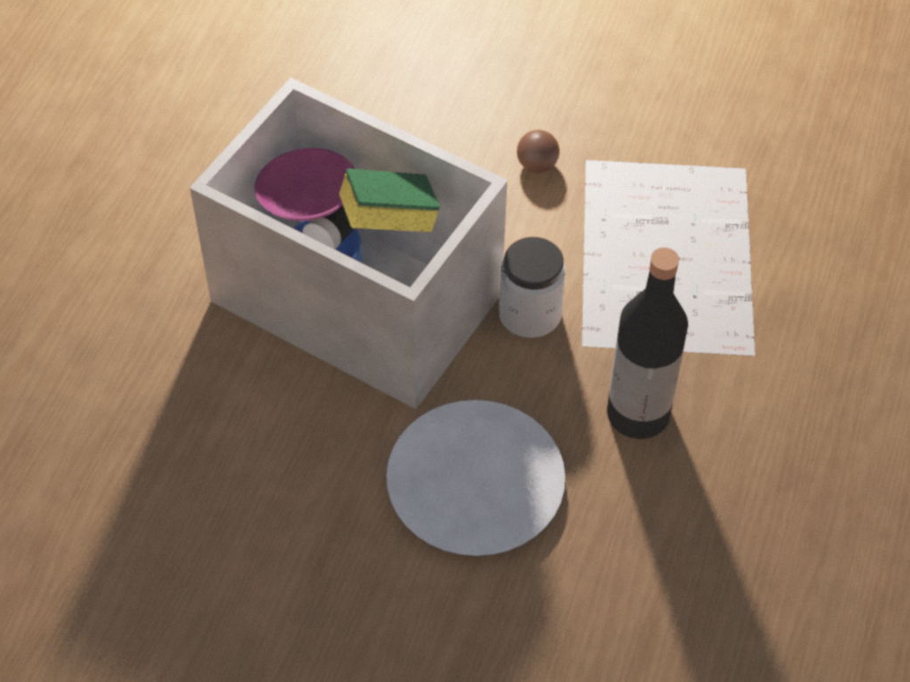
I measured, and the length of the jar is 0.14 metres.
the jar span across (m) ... 0.08
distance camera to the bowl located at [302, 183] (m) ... 2.26
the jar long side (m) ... 0.14
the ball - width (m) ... 0.06
